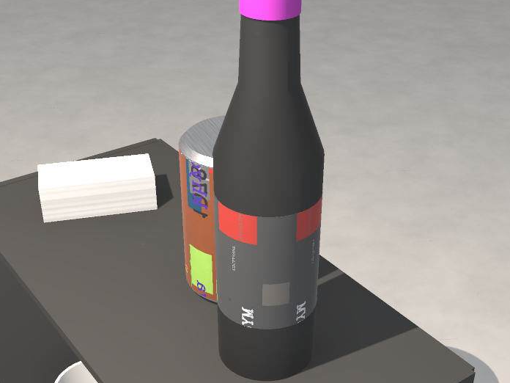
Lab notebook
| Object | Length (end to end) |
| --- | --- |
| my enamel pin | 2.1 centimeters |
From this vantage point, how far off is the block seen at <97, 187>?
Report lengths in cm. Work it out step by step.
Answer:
True size ≈ 8.8 cm
Edges: (39, 193), (154, 181)
Size in pixels = √((154 − 39)² + (193 − 181)²) = 116 px
Focal length ≈ 800 px
Distance = focal length × true size ÷ size in pixels = 800 × 8.8 ÷ 116 = 60.7 cm
